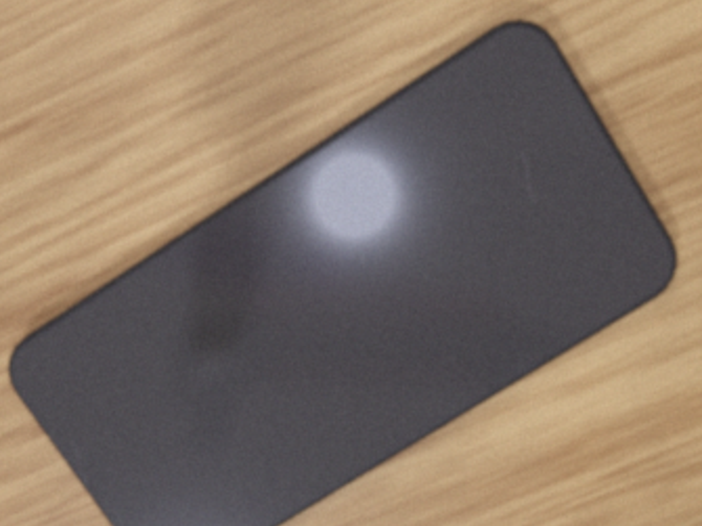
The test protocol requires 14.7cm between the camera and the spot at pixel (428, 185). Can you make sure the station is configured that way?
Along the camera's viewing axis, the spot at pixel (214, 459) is 18.9cm out.
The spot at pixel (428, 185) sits 18.1cm from the camera.
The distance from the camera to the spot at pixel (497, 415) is 19.6cm.
